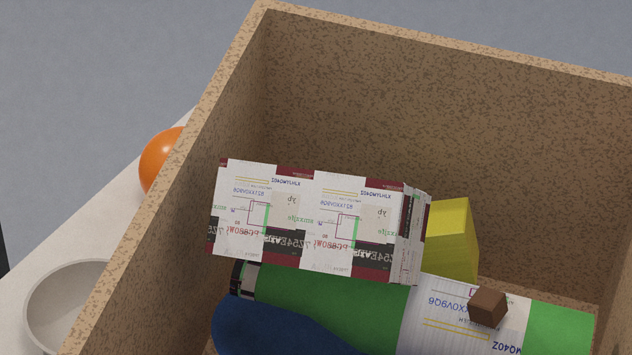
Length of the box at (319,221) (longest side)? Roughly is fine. The longest visible dimension of the box at (319,221) is 5 inches.
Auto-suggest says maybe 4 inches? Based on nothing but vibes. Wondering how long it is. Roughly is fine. The overall length of the box at (319,221) works out to 5 inches.
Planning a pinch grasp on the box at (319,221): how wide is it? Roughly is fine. In reality, the box at (319,221) is 2 inches wide.
